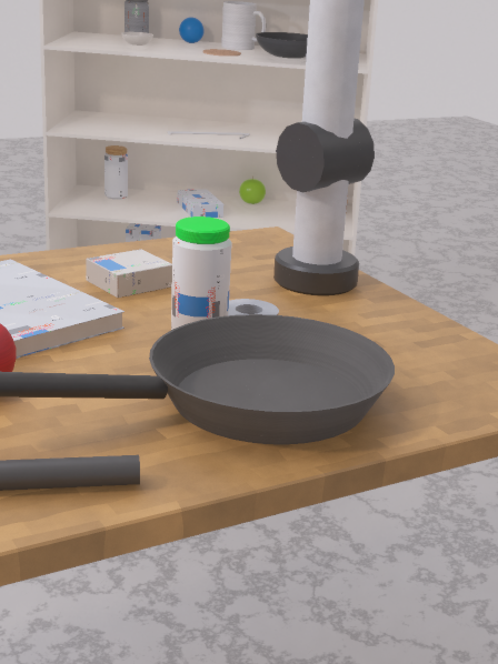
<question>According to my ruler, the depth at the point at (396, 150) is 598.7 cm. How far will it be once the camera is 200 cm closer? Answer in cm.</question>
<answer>398.7 cm</answer>
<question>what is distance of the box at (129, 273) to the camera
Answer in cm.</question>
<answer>131.4 cm</answer>
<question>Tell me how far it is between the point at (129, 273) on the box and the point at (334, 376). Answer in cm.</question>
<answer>32.7 cm</answer>
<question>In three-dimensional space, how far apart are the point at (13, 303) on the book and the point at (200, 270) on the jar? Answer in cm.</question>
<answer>22.5 cm</answer>
